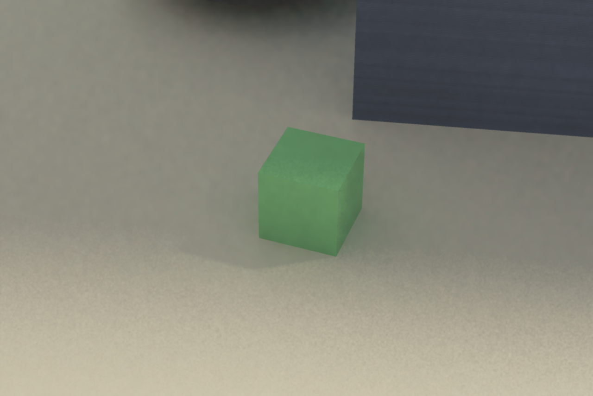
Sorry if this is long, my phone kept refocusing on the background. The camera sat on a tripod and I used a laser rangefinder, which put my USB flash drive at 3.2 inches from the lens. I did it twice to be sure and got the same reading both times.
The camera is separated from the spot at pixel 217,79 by 20 inches.
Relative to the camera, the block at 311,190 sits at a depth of 16 inches.
